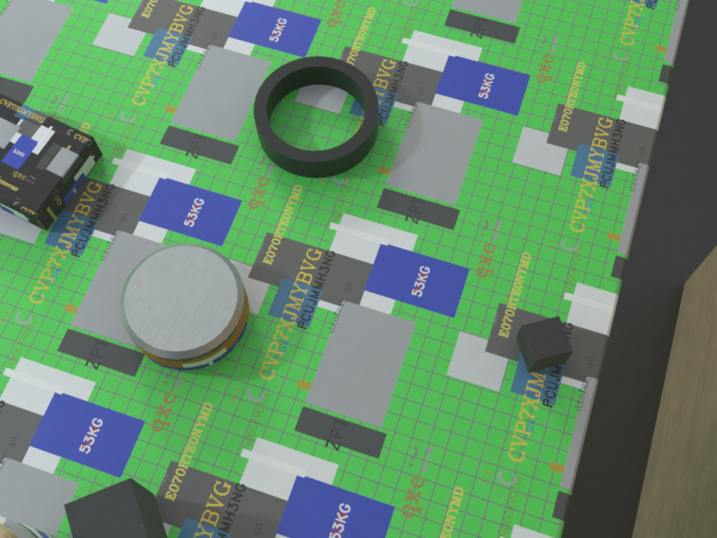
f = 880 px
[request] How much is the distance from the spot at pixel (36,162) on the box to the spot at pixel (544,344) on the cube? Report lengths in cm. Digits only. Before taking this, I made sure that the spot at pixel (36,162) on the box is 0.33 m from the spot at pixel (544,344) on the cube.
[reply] 33
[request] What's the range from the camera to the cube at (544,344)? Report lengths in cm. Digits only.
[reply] 49.8
